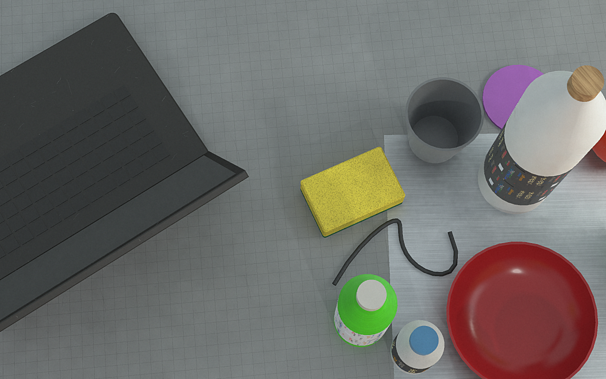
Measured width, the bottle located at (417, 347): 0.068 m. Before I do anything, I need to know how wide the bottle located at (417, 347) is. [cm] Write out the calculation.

Actual span ≈ 6.8 cm (given)
So the width is 6.8 cm.
